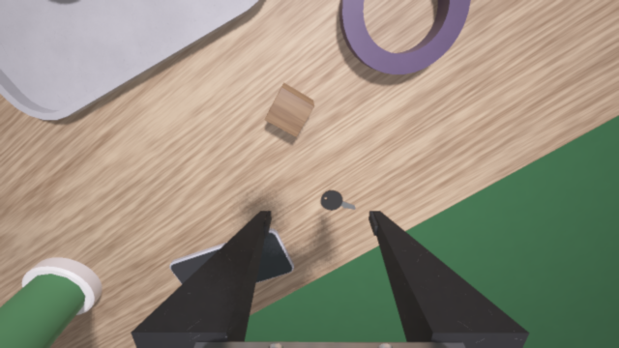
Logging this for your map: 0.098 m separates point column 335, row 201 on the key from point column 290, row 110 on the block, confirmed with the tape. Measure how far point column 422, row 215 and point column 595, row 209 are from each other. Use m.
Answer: 1.003 m
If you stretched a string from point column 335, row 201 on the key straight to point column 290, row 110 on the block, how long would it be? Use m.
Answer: 0.098 m
